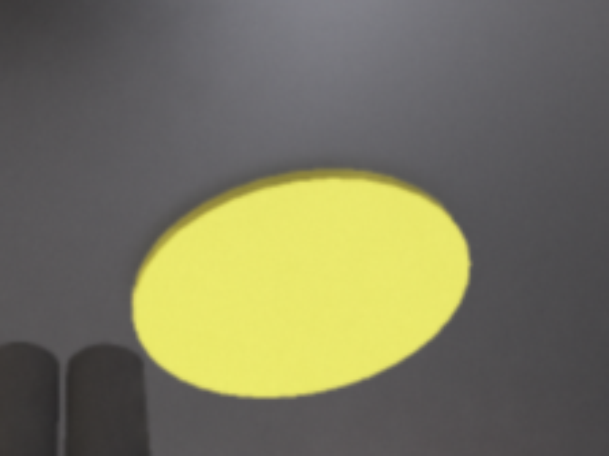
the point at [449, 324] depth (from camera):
25.5 centimetres
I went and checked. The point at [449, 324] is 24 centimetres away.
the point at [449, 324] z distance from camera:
24 centimetres
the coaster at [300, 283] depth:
20.8 centimetres
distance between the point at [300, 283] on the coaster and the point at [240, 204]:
3.5 centimetres
